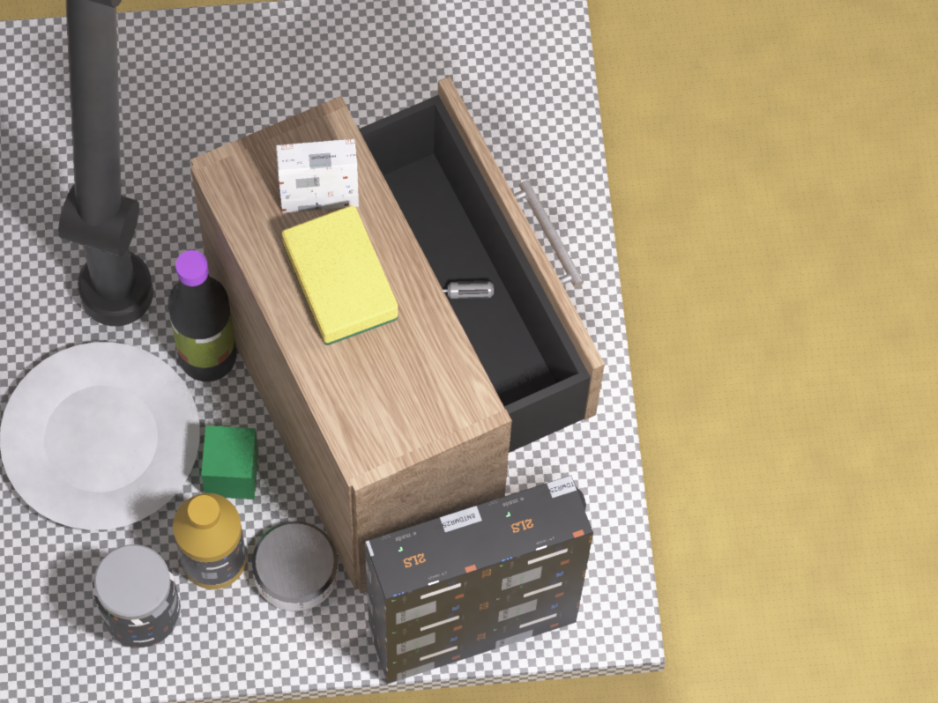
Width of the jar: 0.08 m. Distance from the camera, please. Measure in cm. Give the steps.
Real size = 8.0 cm (your figure)
Edge pixels: (99, 608), (175, 583)
Apparent size = √((175 - 99)² + (608 - 583)²) = 80 px
Focal length ≈ 2820 px
Distance from the camera = focal length · real size / apparent size = 2820 · 8.0 / 80 = 282.0 cm
